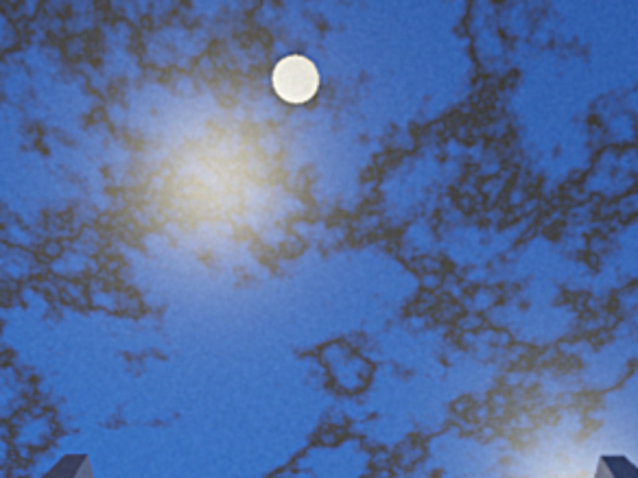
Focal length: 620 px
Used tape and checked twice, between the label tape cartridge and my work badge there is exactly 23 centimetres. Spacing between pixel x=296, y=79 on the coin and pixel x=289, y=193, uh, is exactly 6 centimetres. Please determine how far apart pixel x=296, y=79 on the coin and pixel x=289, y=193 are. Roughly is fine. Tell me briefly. 6 centimetres, going by the figure you gave.
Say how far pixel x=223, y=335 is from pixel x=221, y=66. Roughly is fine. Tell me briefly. It comes to 16 centimetres.
